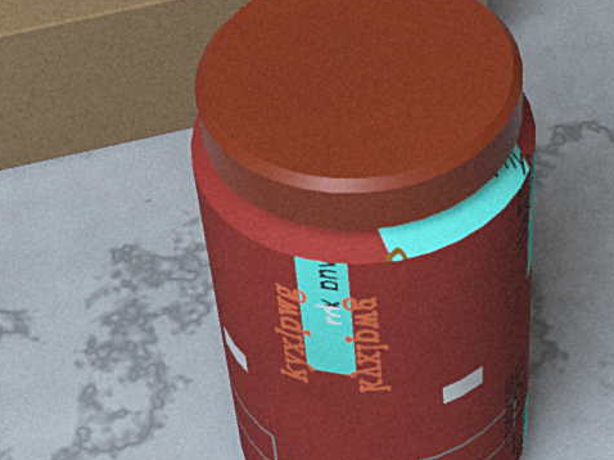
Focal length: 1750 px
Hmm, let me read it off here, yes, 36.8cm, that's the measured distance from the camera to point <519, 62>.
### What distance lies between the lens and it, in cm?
36.8cm

